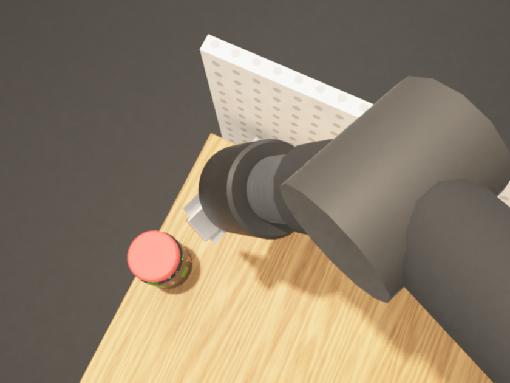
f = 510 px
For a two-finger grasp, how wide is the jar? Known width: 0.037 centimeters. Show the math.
0.037 centimeters can't be right, so I'll go by the picture.
Distance from the camera ≈ 56.4 cm
Opposite edges: (152, 284), (168, 233)
Size in pixels = √((168 - 152)² + (284 - 233)²) = 53 px
Physical size = distance from the camera × size in pixels / focal length = 56.4 × 53 / 510 = 5.9 cm
